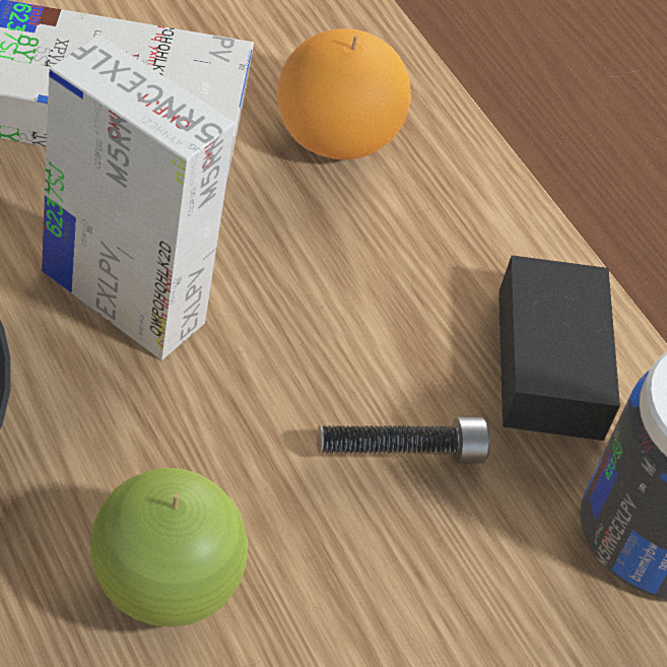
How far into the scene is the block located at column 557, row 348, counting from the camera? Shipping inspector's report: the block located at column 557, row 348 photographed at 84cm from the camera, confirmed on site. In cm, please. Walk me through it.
Depth = 84.0 cm (your figure)
Answer: 84.0 cm
